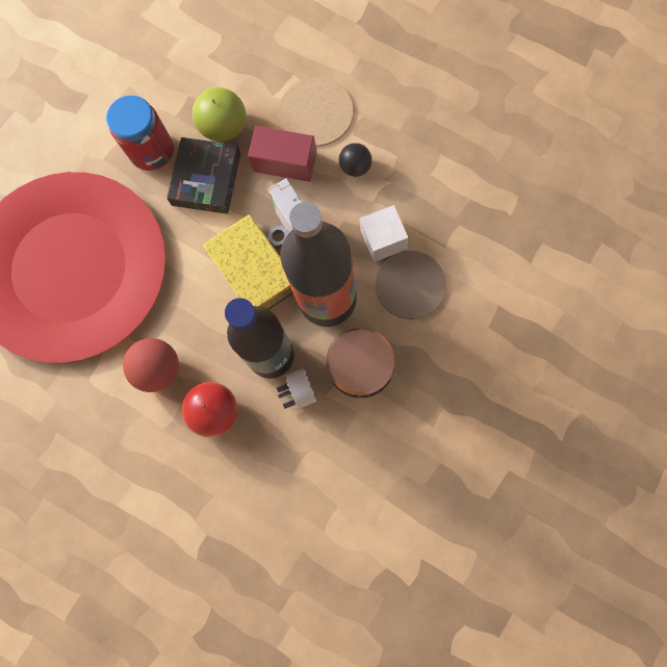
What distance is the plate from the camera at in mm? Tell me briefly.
Maybe 1067 mm.
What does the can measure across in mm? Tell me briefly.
Maybe 83 mm.
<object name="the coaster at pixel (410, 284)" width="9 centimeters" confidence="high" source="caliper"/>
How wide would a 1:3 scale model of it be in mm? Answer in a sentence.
Going by the figure you gave, it's 30 mm.
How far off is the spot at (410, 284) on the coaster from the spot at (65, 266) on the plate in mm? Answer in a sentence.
It comes to 450 mm.
